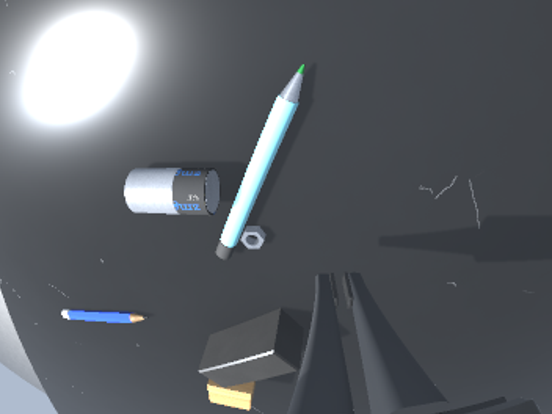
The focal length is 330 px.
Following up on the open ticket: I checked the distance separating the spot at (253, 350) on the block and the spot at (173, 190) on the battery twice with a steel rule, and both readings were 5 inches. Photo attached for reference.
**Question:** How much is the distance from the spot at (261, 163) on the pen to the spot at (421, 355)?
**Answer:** 8.9 inches

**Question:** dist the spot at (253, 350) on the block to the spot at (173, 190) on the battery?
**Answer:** 5 inches

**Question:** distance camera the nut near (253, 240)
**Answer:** 8 inches

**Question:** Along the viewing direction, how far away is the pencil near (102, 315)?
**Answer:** 10.8 inches

